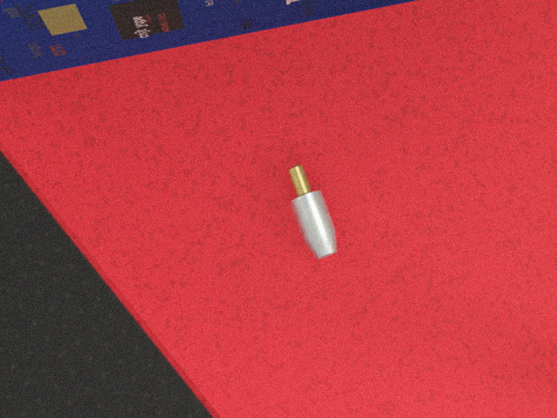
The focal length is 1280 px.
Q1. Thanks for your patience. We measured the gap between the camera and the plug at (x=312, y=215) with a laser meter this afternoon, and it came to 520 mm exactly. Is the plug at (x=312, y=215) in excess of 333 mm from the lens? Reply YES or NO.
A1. YES.

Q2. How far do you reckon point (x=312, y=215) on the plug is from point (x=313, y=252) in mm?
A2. Approx. 15 mm.

